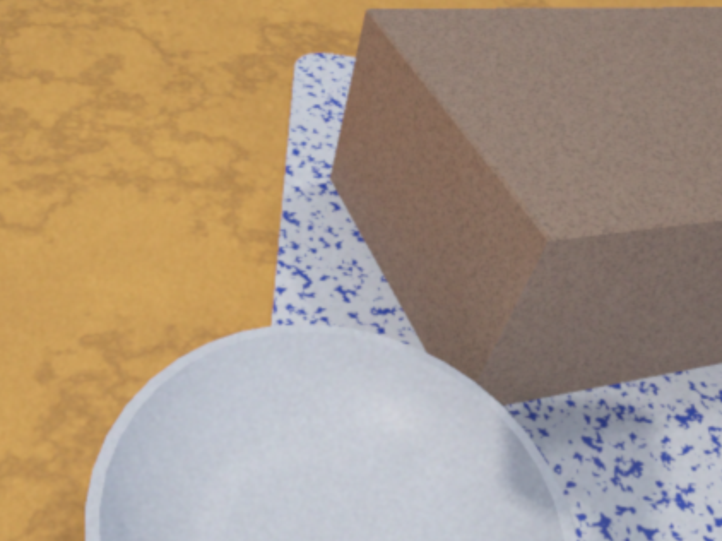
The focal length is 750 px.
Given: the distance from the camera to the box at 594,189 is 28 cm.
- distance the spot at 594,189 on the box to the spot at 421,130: 8 cm
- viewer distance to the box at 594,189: 28 cm
